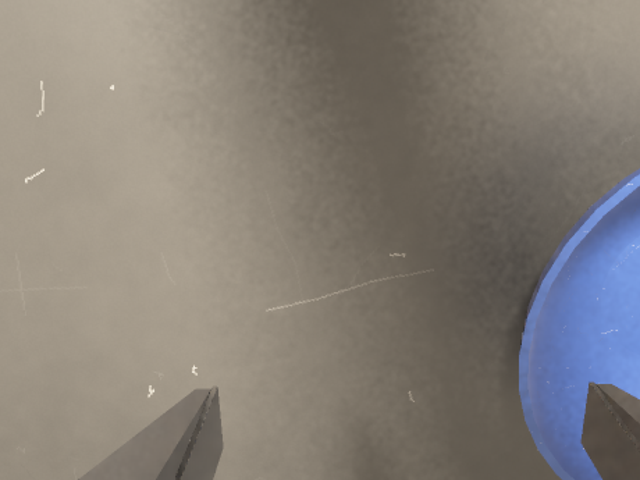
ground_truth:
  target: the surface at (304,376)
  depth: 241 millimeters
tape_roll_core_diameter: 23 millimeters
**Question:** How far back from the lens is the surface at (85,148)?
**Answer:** 211 millimeters

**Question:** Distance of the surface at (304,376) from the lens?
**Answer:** 241 millimeters

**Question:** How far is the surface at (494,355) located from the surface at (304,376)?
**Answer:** 80 millimeters

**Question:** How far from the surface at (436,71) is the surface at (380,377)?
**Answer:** 125 millimeters

